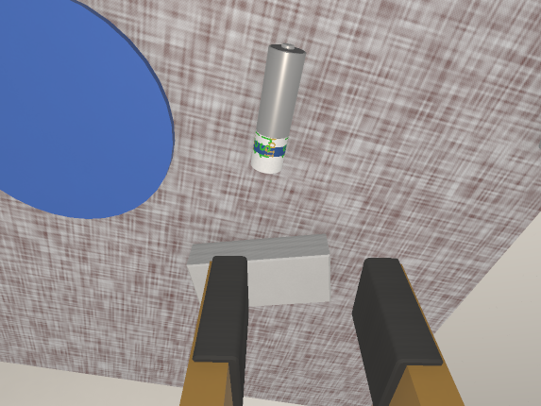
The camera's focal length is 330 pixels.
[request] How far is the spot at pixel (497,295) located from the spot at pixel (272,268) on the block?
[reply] 1536 mm
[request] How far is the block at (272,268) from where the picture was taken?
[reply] 172 mm
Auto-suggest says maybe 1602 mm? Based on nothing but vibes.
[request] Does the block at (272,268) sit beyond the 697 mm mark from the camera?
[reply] Nope
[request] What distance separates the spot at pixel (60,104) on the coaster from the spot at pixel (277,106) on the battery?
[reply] 91 mm
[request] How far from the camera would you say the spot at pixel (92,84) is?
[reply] 134 mm
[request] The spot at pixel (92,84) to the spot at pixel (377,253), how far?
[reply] 163 mm
